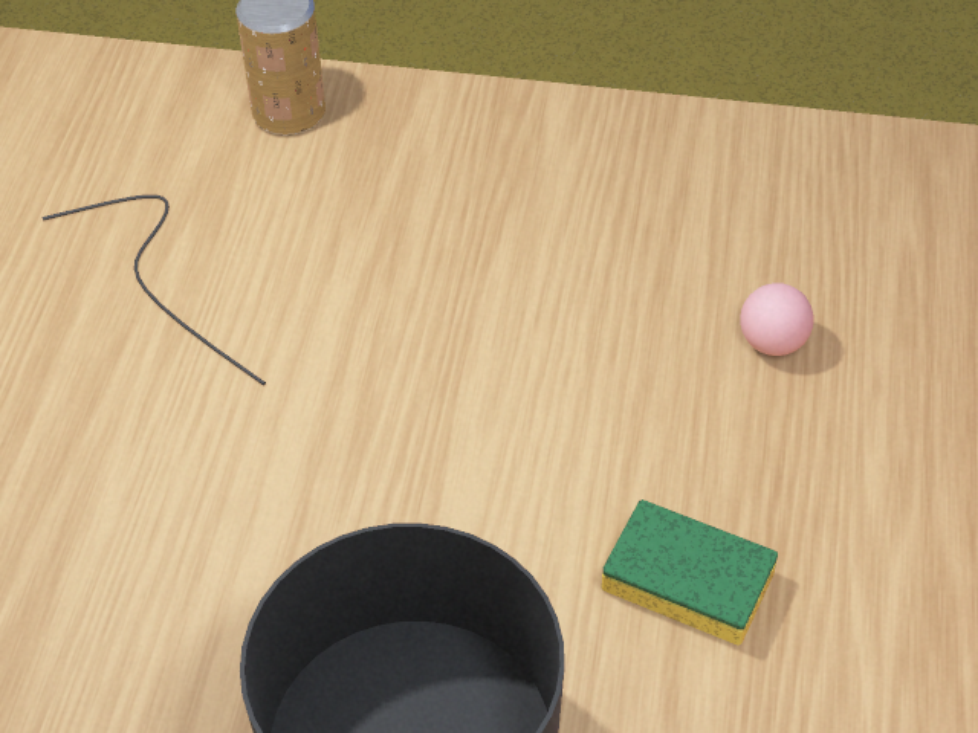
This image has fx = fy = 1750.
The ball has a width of 5 cm.
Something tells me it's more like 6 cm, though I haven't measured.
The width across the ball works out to 5 cm.
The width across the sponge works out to 7 cm.
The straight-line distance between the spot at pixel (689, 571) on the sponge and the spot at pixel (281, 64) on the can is 57 cm.
